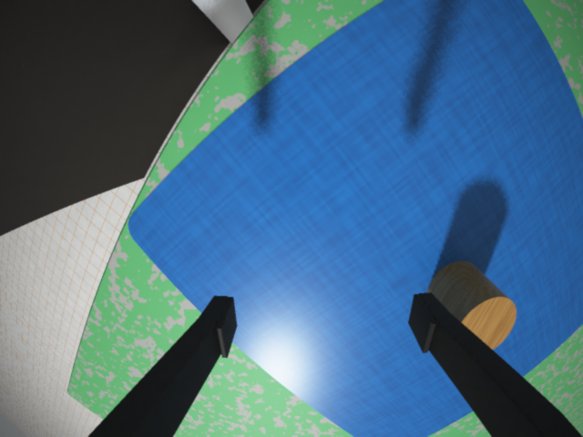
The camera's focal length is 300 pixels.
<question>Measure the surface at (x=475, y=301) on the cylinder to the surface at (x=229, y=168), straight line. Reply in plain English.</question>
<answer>Just about 16.5 centimetres.</answer>
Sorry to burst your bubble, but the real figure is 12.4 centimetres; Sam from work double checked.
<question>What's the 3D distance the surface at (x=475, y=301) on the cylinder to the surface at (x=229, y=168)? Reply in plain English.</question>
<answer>Straight line: 12.4 centimetres.</answer>
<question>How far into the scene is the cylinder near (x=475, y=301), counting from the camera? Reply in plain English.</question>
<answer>The depth is 10.7 centimetres.</answer>
